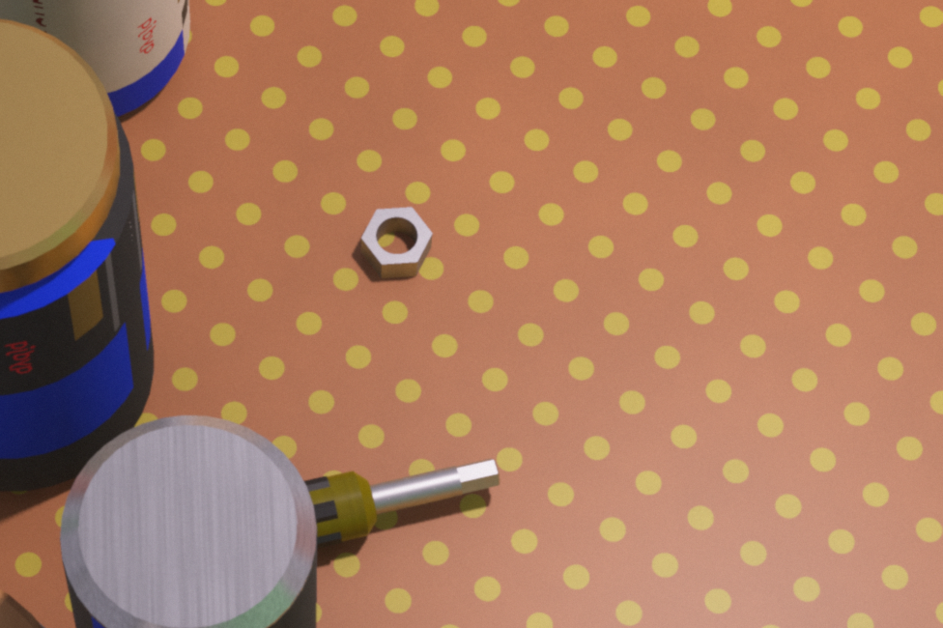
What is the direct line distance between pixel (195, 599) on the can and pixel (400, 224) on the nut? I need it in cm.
21 cm
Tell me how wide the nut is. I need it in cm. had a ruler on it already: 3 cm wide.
3 cm
